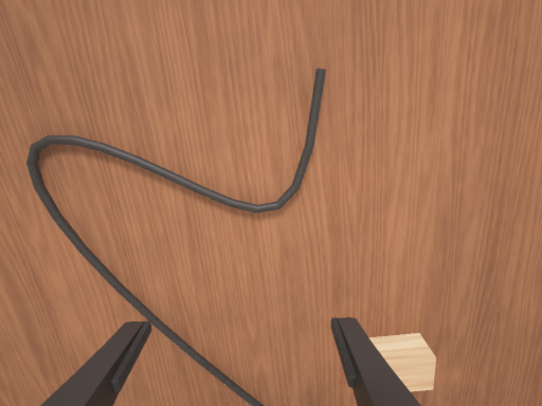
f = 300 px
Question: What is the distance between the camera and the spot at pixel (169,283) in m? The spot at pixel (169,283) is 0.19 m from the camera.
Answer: 0.19 m

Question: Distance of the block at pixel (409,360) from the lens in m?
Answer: 0.186 m

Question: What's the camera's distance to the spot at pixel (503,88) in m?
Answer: 0.157 m

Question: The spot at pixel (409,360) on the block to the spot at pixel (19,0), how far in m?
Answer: 0.285 m

